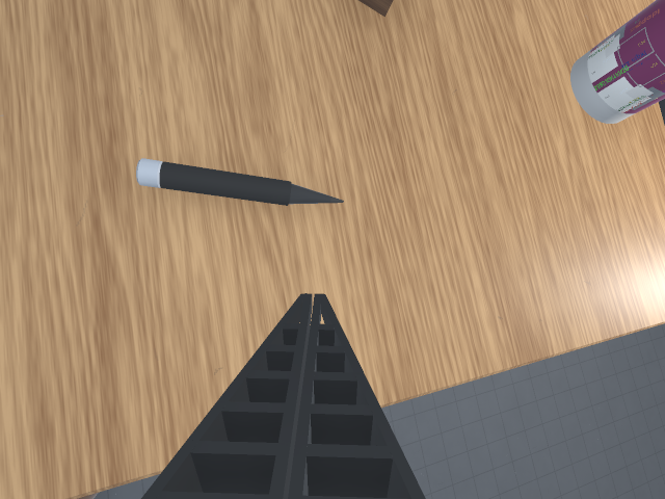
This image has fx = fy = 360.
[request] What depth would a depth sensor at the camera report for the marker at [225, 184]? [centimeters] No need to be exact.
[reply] 19
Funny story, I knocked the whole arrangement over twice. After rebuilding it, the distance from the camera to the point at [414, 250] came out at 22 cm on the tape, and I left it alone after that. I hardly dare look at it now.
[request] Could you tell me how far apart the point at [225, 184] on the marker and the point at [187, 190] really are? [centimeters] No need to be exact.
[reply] 2
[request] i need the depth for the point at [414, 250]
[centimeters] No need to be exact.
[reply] 22
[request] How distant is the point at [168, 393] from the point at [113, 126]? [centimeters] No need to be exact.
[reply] 14
